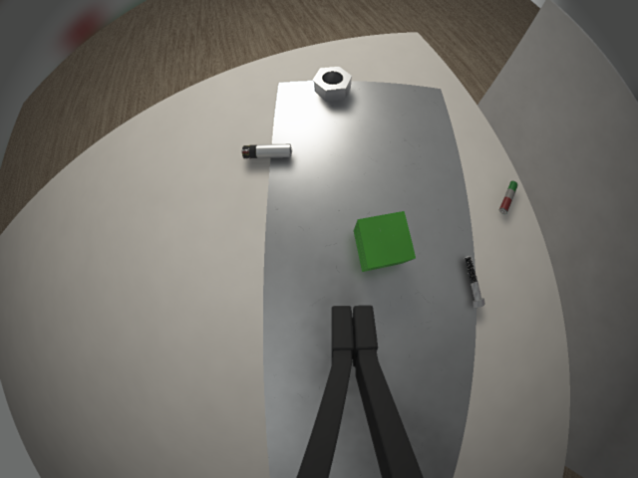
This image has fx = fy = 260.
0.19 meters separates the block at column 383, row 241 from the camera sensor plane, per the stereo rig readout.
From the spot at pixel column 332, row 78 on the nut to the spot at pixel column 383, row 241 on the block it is 0.206 meters.
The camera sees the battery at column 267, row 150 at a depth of 0.238 meters.
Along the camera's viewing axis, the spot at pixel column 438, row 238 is 0.227 meters out.
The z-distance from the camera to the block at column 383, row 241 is 0.19 meters.
